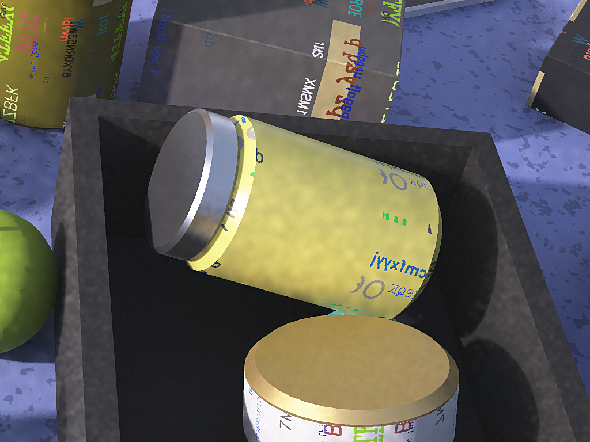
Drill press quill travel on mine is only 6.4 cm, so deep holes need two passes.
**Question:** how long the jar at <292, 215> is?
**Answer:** Estimated 12.7 cm.

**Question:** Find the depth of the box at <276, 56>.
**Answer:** 74.6 cm, roughly.

